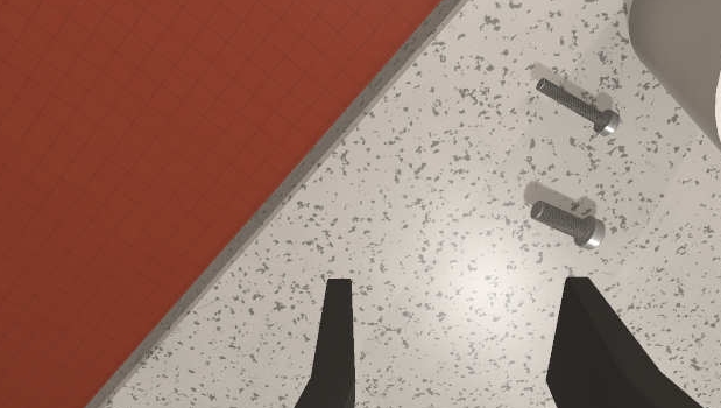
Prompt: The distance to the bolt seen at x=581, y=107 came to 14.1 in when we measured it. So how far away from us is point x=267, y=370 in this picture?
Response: Depth: 17.5 in.

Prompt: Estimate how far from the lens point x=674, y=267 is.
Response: 16.6 in from the camera.

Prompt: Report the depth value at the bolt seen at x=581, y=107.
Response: 14.1 in from the camera.

